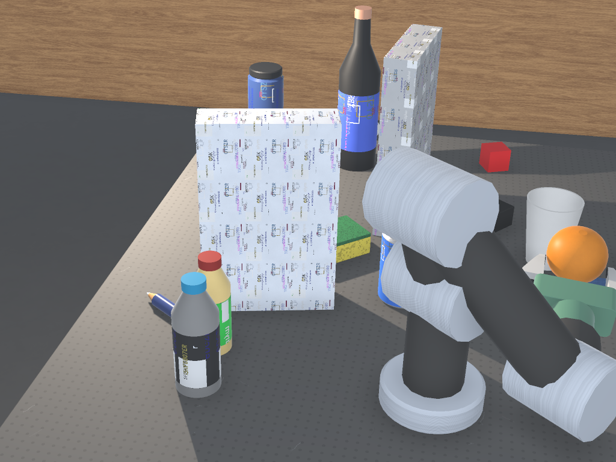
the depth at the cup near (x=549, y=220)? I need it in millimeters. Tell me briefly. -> The cup near (x=549, y=220) sits 1353mm from the camera.
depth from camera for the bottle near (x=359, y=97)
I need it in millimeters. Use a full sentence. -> The range from the camera to the bottle near (x=359, y=97) is 1634mm.
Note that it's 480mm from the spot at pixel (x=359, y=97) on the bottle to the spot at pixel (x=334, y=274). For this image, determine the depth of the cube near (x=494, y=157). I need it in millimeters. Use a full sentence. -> The z-distance from the camera to the cube near (x=494, y=157) is 1711mm.
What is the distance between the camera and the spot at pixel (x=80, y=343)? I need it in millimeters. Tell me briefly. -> The depth of the spot at pixel (x=80, y=343) is 1220mm.
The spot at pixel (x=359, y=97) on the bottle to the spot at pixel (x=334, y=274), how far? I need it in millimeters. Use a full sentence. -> Between the spot at pixel (x=359, y=97) on the bottle and the spot at pixel (x=334, y=274), the distance is 480mm.
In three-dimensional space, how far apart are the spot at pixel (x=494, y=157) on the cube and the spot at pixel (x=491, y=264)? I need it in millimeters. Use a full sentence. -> The 3D distance between the spot at pixel (x=494, y=157) on the cube and the spot at pixel (x=491, y=264) comes to 786mm.
